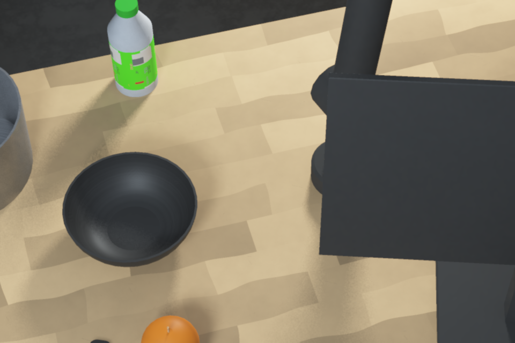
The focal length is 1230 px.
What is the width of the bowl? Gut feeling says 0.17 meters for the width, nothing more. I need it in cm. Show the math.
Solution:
Depth ≈ 156.5 cm
Opposite edges: (62, 209), (196, 209)
Apparent size = 196 - 62 = 134 px
Actual size = depth * apparent size / focal length = 156.5 * 134 / 1230 = 17.0 cm
